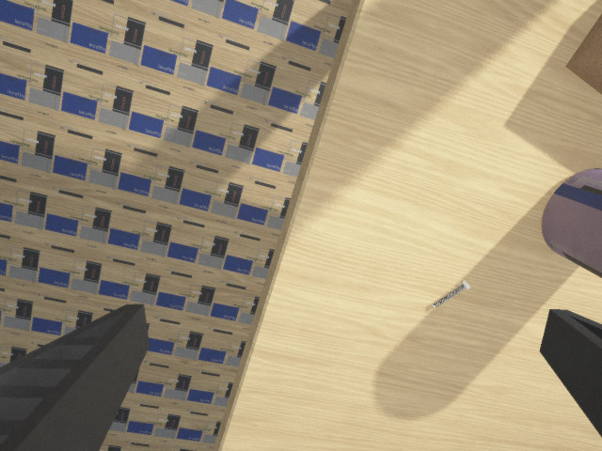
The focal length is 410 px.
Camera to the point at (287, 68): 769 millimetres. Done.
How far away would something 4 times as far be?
3076 millimetres
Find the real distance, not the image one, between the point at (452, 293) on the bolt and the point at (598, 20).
roughly 152 millimetres
